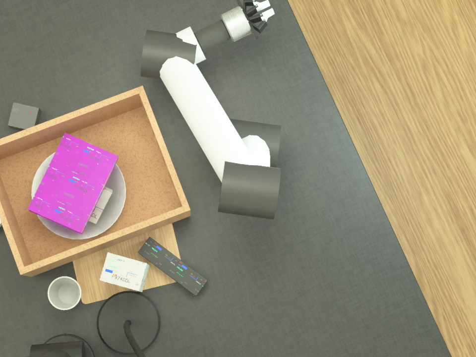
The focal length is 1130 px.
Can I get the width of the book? The width of the book is 0.14 m.
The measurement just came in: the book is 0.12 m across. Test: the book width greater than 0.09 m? yep
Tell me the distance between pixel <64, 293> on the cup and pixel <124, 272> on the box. Measured in 3D, the distance from pixel <64, 293> on the cup to pixel <124, 272> on the box is 0.19 m.
